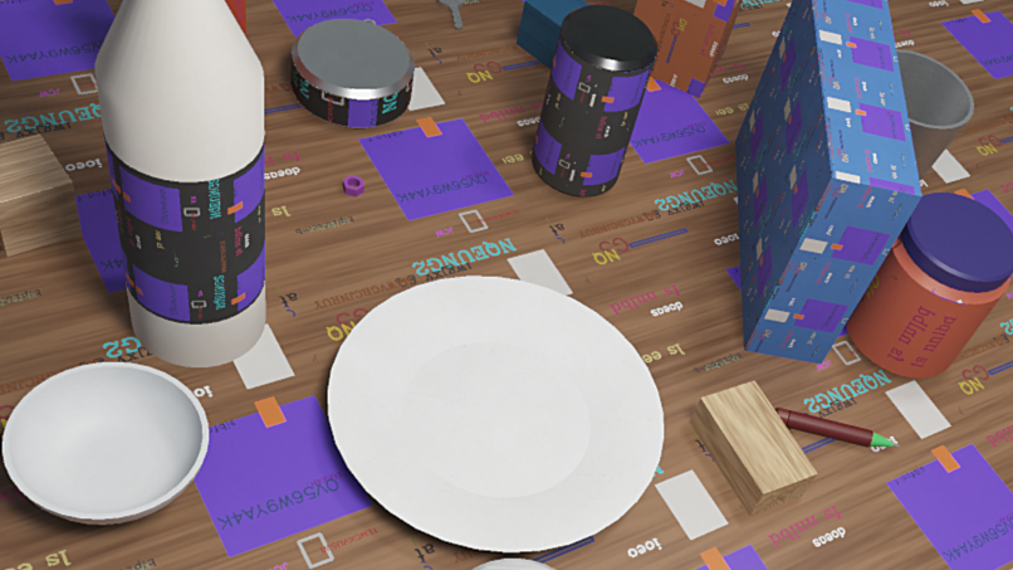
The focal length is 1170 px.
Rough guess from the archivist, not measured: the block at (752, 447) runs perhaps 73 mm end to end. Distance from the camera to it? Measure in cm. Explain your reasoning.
True size ≈ 8.1 cm
Edges: (718, 392), (787, 501)
Apparent size = √((787 − 718)² + (501 − 392)²) = 129 px
Depth = focal length × true size ÷ apparent size = 1170 × 8.1 ÷ 129 = 73.5 cm
